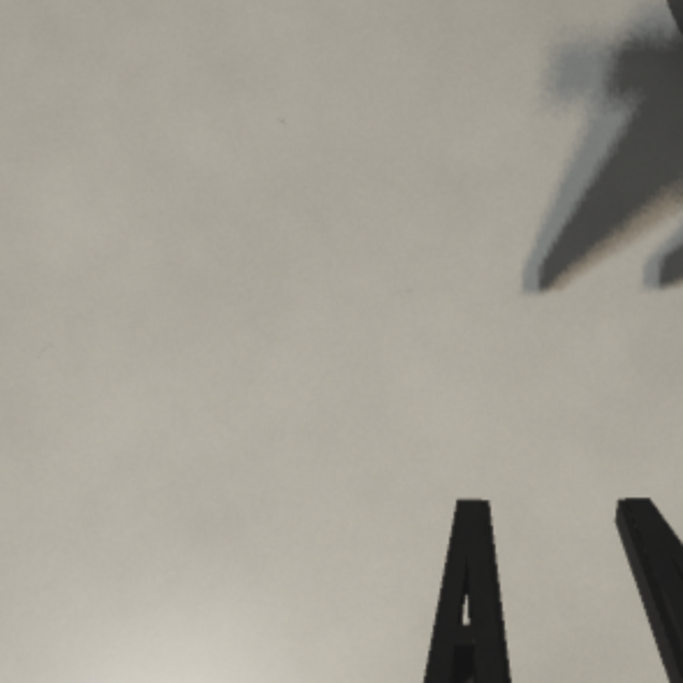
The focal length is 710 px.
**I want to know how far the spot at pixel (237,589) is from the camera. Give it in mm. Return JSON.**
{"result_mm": 168}

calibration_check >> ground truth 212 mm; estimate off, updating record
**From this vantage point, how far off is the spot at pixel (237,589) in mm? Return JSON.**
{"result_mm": 212}

